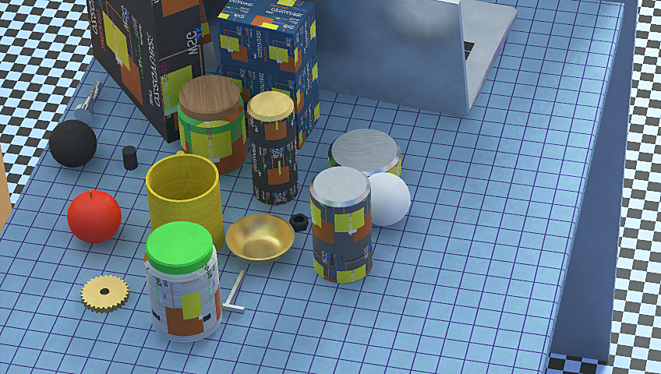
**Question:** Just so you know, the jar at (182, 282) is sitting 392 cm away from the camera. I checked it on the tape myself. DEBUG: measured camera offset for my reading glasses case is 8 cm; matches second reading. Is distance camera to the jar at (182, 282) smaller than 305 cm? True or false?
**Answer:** False.

